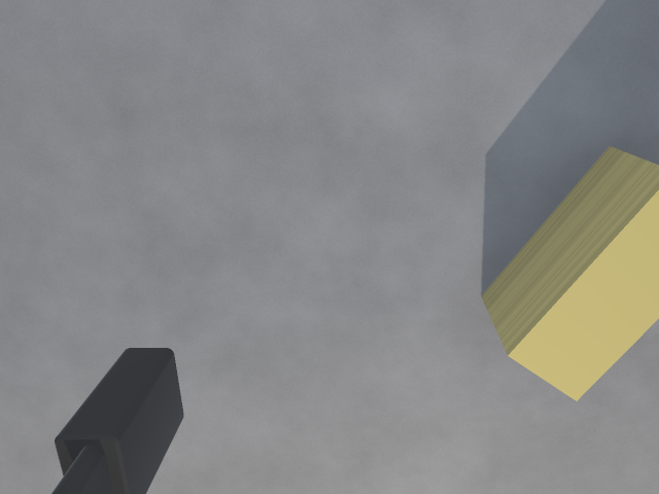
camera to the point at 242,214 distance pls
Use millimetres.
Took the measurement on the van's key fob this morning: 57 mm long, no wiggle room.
approx. 280 millimeters
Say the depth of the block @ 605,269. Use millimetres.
approx. 213 millimeters
